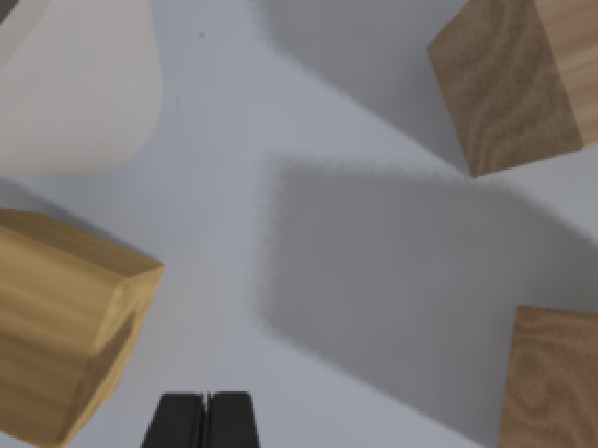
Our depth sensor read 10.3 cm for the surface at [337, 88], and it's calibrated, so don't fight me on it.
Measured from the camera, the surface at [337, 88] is 10.3 cm away.
